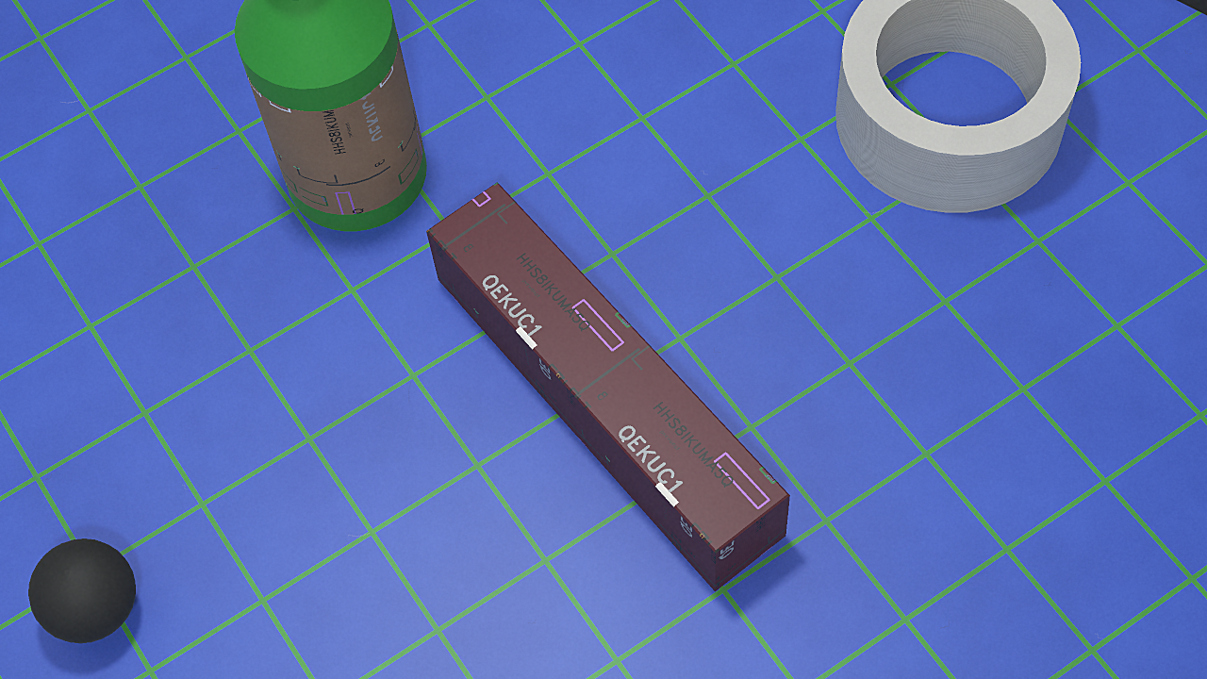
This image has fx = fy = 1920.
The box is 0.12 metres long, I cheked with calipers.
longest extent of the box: 0.12 metres
